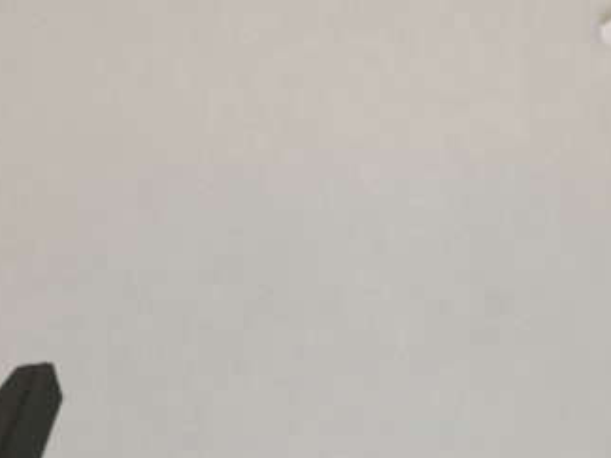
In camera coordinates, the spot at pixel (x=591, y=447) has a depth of 27.5cm.
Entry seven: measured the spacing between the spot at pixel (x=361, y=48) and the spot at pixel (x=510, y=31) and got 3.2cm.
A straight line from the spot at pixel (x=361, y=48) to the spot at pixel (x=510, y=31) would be 3.2cm long.
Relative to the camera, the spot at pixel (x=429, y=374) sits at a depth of 26.3cm.
